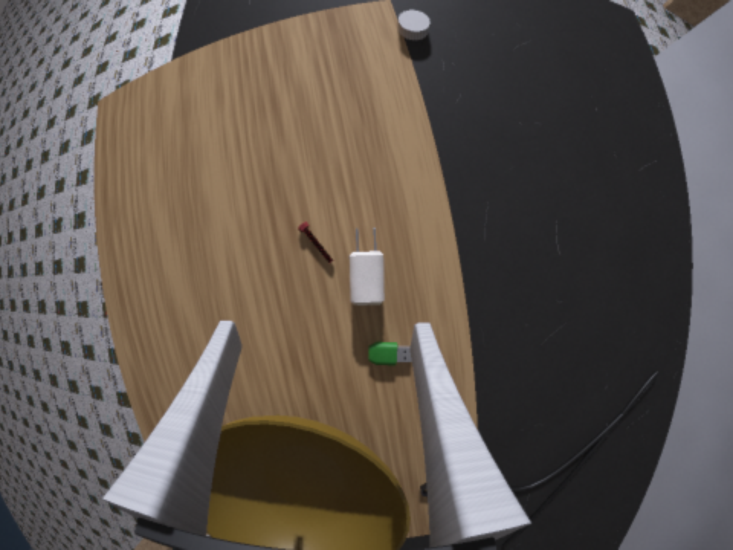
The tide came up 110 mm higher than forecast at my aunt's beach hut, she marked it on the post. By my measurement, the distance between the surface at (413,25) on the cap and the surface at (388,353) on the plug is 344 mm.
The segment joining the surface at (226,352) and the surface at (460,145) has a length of 279 mm.
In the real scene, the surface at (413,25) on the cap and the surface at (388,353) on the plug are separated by 344 mm, point to point.
